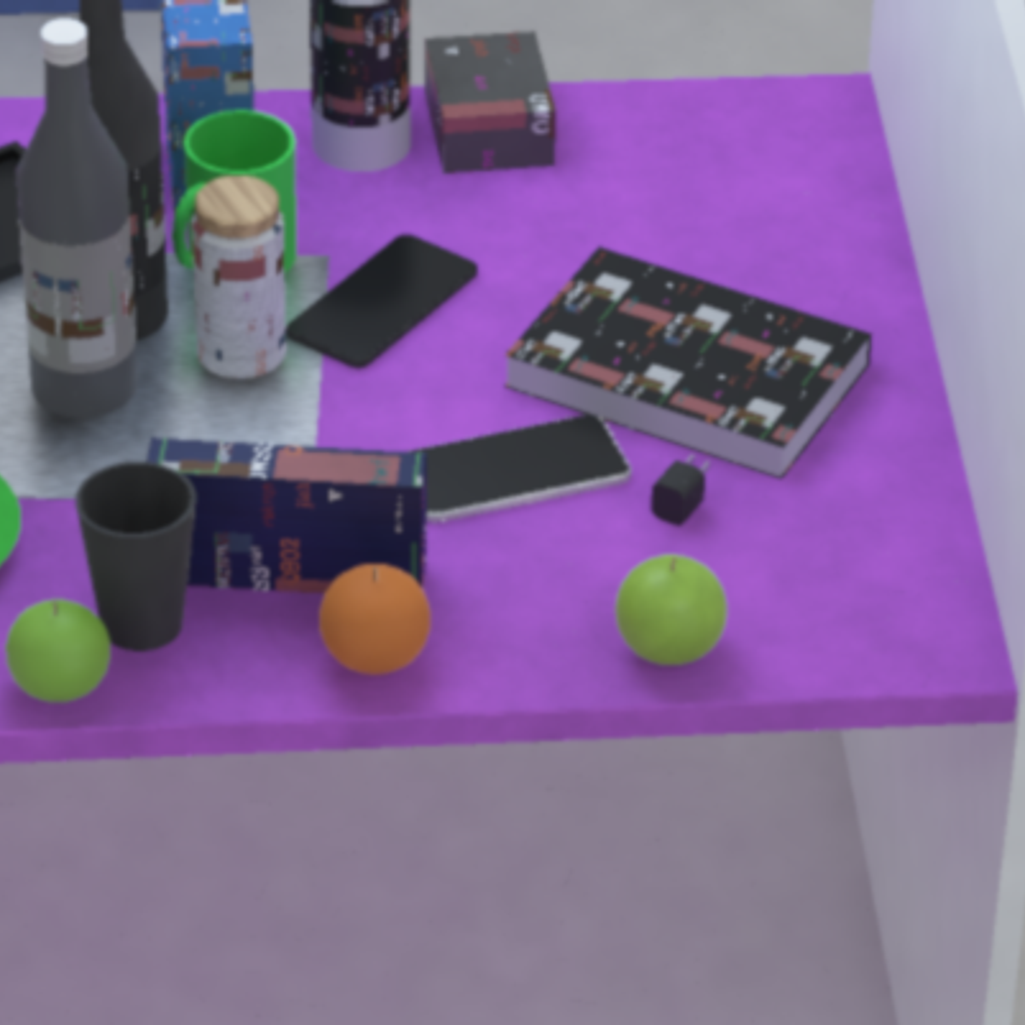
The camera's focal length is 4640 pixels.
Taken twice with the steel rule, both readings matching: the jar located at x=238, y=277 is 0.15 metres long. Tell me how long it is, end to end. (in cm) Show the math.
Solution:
Actual size = 15.0 cm, as given
No estimate is needed, so the answer is 15.0 cm.
